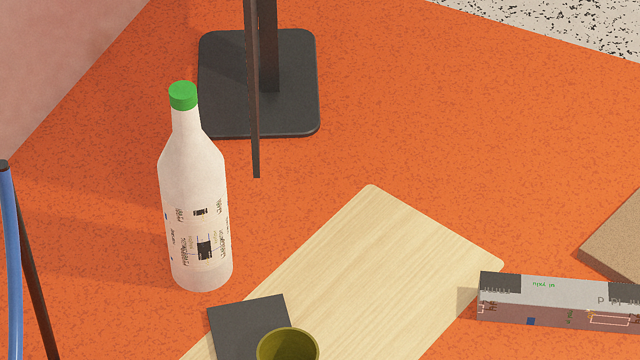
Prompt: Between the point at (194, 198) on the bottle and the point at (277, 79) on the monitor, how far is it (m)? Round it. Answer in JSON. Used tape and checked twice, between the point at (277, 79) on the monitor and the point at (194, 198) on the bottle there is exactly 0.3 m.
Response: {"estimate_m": 0.3}

